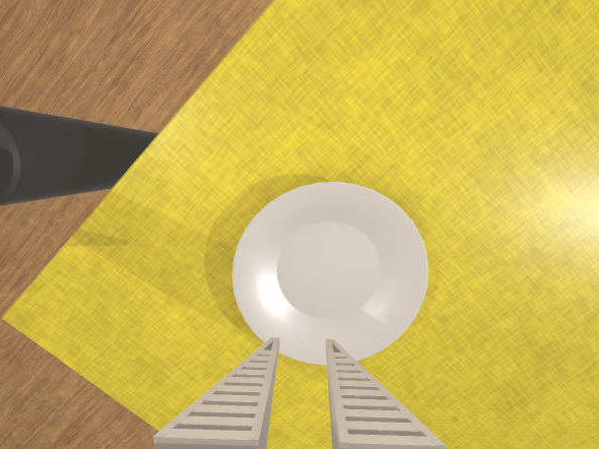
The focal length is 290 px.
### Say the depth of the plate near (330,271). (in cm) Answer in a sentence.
The depth is 27.9 cm.

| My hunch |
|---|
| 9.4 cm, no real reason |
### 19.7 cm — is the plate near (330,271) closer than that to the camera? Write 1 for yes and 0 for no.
0

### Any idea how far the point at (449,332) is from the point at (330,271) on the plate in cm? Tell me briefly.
About 14.5 cm.

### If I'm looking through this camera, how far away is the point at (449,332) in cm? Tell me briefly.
Somewhere near 29.6 cm.

